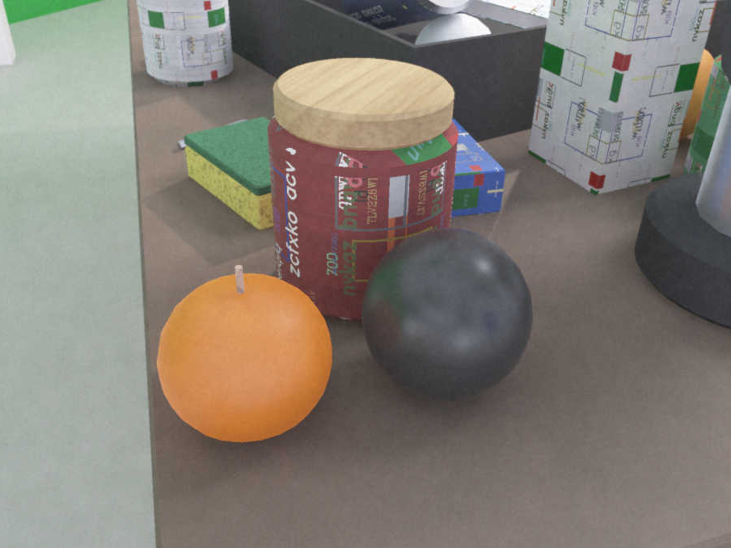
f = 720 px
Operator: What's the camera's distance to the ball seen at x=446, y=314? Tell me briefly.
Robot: Depth: 24.8 centimetres.
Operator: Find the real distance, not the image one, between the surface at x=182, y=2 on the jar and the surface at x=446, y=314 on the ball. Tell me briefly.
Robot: Roughly 41 centimetres.
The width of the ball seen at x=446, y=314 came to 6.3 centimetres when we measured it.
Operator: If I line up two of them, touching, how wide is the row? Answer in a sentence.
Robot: That comes to 12.6 centimetres.
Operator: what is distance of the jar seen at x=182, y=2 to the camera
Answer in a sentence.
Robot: The depth is 54.2 centimetres.
